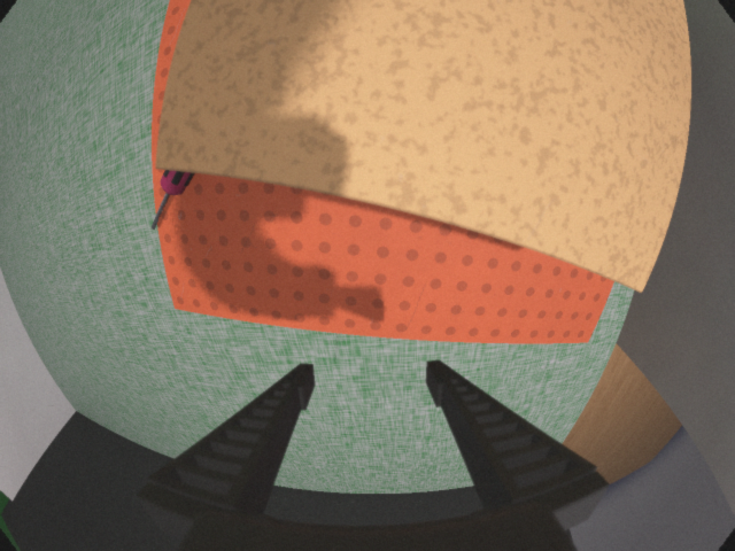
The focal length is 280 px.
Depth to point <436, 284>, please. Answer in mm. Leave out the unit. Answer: 168
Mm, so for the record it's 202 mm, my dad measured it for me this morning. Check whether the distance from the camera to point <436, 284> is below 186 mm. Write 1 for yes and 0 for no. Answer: 0
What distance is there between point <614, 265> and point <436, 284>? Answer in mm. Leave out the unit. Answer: 129
